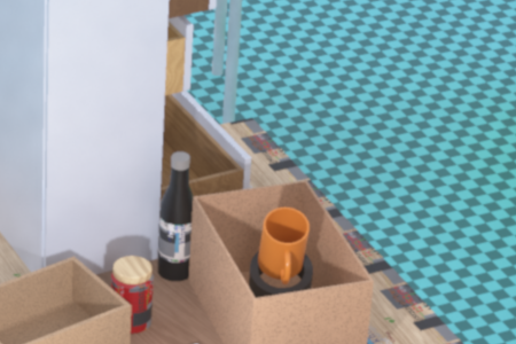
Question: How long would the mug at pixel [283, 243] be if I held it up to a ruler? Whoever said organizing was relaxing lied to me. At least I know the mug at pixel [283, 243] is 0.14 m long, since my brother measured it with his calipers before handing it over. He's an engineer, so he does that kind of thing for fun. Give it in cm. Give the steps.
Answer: True size = 14.0 cm (your figure)
No estimate is needed, so the answer is 14.0 cm.
